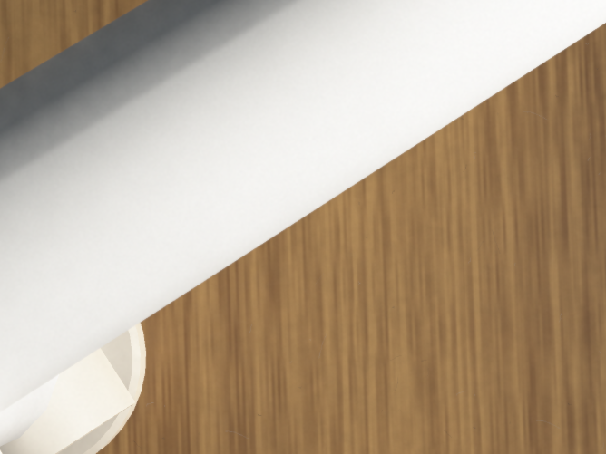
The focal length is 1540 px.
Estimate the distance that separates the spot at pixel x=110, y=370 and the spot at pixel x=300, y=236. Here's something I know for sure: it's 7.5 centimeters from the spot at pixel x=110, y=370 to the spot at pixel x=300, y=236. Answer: 7.5 centimeters
